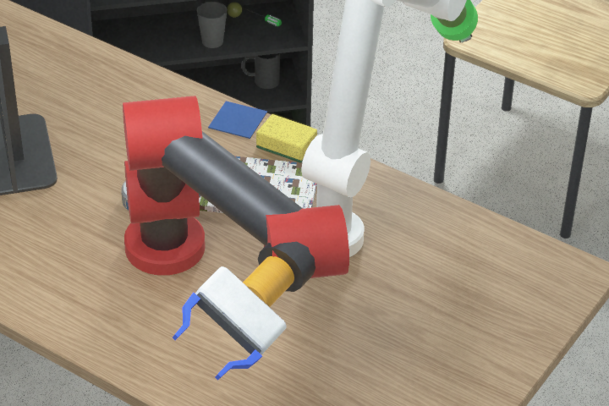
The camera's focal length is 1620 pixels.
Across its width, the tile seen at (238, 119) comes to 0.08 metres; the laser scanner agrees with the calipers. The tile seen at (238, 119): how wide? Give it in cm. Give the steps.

Physical size = 8.0 cm, as given
So the width is 8.0 cm.
